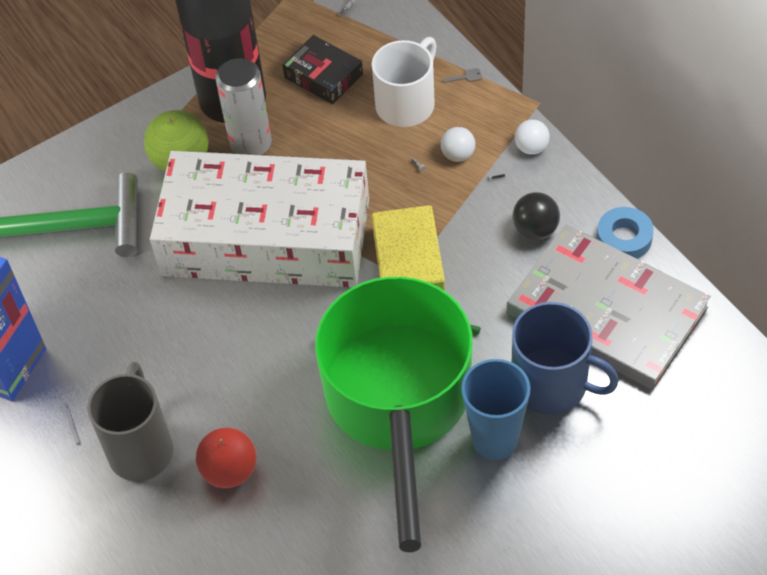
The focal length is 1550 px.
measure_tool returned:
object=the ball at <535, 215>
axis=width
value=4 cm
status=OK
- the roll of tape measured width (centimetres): 5
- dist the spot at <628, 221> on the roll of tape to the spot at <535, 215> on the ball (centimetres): 9
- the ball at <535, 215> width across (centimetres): 4
